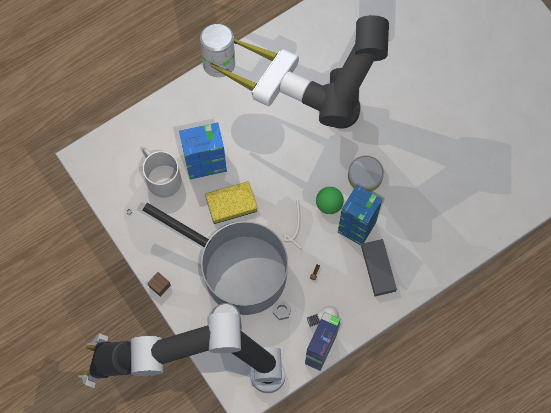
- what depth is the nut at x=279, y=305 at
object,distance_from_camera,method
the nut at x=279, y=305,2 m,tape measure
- 2 m
